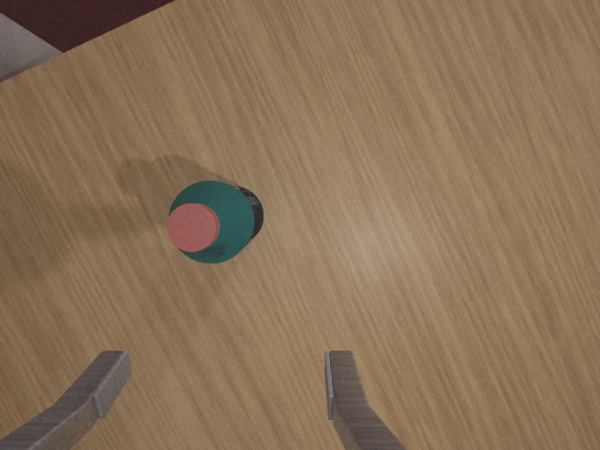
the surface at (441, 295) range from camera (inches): 15.9
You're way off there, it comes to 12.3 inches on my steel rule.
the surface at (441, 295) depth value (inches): 12.3
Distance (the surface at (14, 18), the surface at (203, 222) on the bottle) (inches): 43.2
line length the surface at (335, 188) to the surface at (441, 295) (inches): 5.2
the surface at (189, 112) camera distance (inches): 11.7
